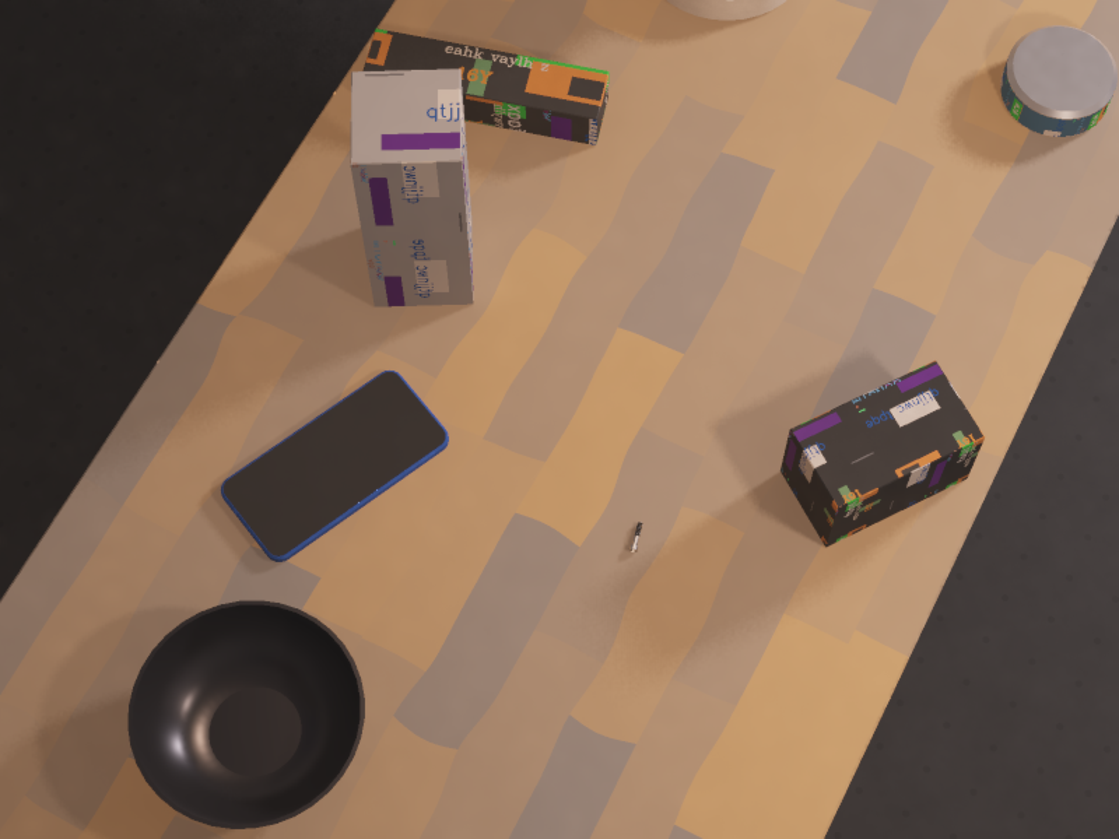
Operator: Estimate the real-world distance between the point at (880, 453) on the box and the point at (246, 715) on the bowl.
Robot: 0.47 m
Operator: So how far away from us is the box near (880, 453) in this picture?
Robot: 1.51 m
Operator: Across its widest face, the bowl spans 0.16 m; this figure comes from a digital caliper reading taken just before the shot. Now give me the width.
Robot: 0.16 m
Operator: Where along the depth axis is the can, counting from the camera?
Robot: 1.72 m
